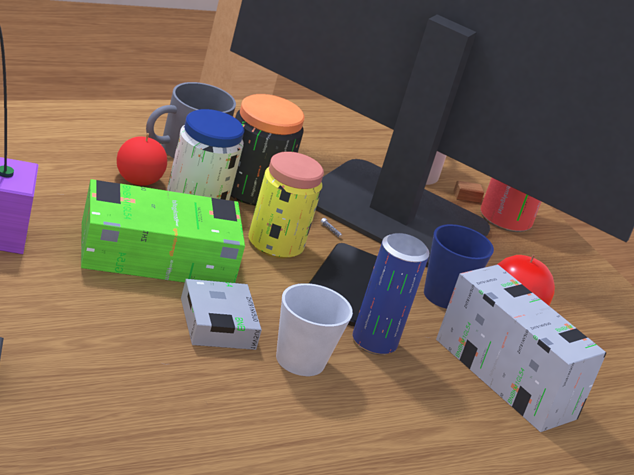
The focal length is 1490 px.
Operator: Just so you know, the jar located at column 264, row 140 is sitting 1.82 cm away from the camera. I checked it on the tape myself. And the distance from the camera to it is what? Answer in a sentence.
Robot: It looks closer to 1.82 m, so I'd double-check that 1.82 cm.
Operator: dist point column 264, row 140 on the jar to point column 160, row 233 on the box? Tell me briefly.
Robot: roughly 0.24 m
